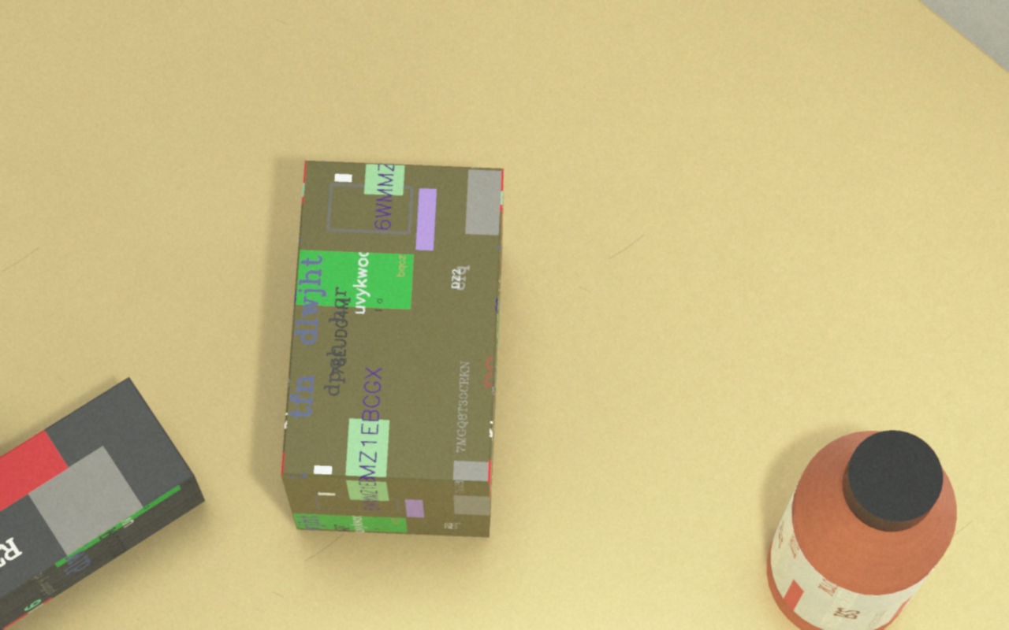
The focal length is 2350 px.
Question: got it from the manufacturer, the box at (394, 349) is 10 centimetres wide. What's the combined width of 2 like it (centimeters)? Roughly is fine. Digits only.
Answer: 20

